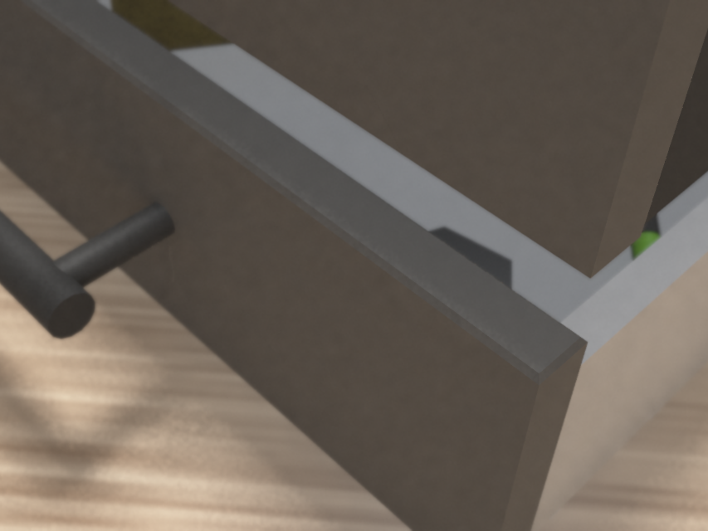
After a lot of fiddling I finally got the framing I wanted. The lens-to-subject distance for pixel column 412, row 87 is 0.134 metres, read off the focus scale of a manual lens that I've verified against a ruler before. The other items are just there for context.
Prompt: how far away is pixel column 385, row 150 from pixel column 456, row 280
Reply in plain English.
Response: 0.118 metres

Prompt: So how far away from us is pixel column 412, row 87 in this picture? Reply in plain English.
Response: The depth is 0.134 metres.

